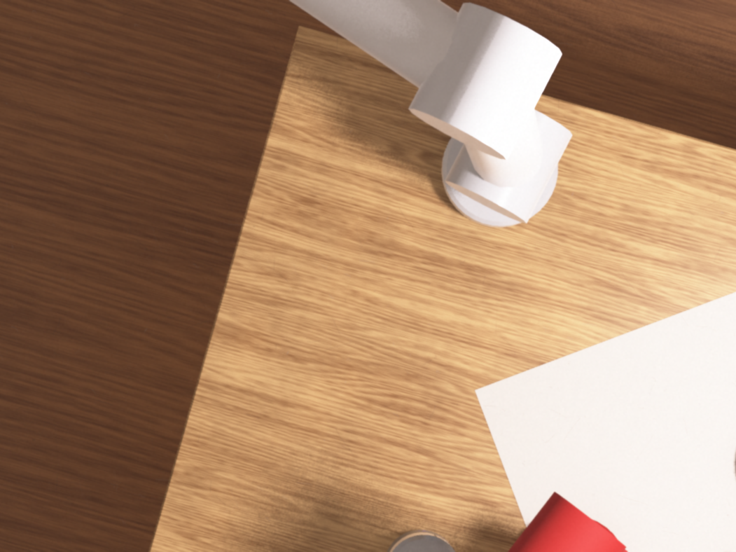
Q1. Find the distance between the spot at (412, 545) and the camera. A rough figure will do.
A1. 2.8 meters.

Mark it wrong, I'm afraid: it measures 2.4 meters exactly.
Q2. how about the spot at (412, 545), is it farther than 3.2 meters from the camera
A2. No.

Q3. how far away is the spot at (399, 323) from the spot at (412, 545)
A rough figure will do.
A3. 0.2 meters.

